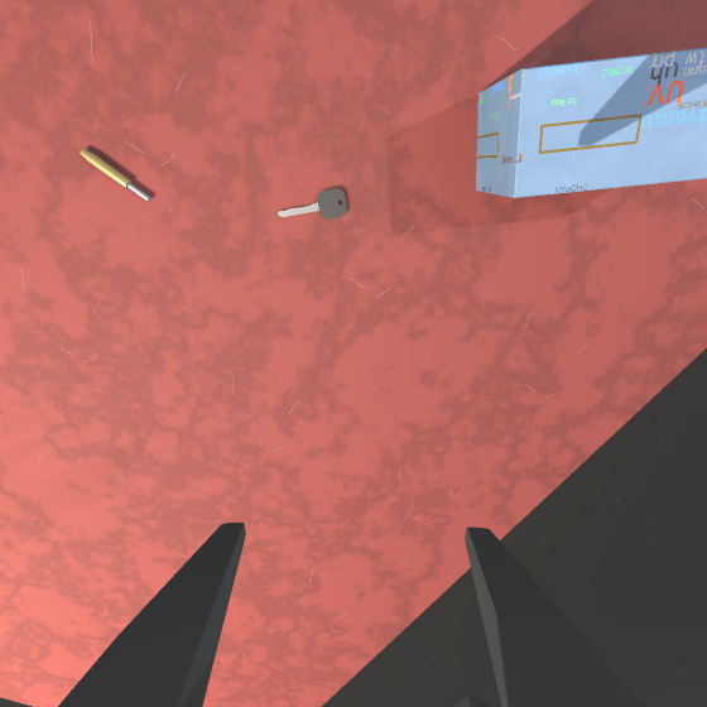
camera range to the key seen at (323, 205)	33 cm
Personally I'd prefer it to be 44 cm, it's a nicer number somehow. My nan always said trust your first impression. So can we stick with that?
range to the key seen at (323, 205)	33 cm
